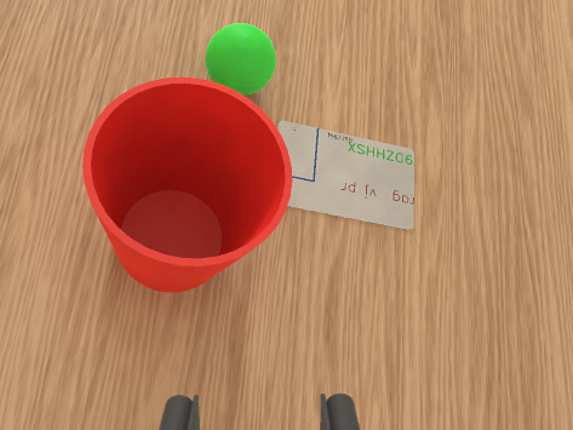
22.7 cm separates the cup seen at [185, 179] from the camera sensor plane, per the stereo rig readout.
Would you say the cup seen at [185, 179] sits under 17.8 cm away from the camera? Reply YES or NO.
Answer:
NO
